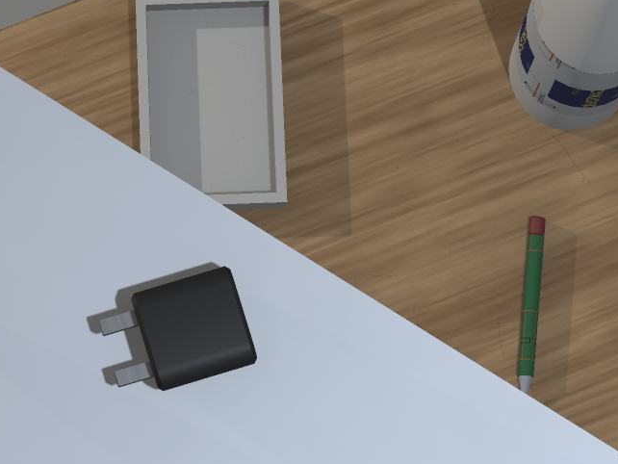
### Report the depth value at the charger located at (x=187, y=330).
~47.2 inches

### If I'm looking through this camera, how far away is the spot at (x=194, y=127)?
~71.1 inches

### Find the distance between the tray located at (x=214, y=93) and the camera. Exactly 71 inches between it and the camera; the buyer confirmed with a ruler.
71 inches

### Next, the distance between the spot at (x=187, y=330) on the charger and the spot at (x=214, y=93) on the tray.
~24.5 inches

